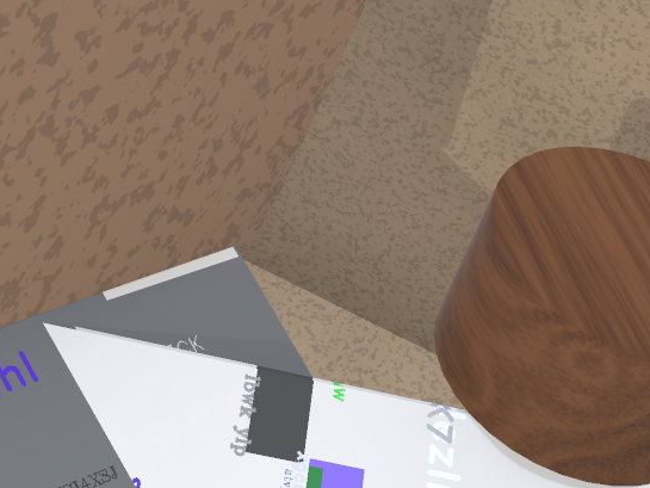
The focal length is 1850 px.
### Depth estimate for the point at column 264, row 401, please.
30.2 cm

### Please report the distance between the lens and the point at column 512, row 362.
30 cm

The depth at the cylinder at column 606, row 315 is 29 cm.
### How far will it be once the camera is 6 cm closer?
23 cm

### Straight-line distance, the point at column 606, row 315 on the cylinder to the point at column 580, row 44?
9.2 cm

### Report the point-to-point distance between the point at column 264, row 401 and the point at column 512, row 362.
4 cm

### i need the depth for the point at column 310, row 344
45.2 cm

